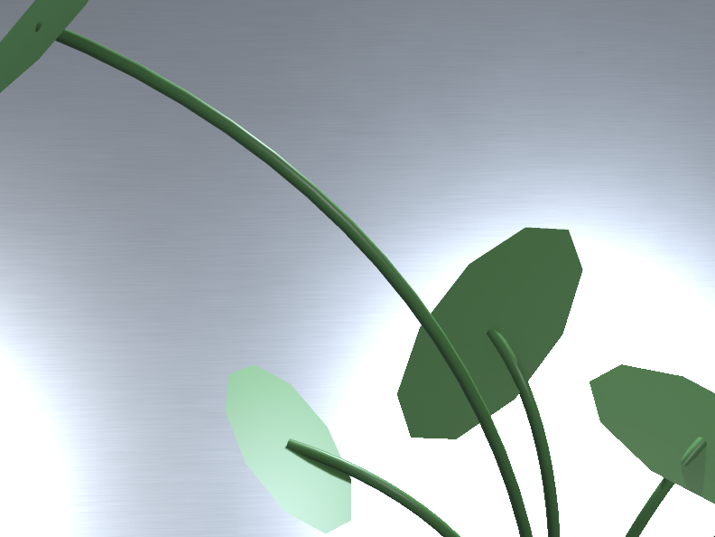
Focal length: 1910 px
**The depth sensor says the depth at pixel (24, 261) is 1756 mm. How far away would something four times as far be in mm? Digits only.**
7024

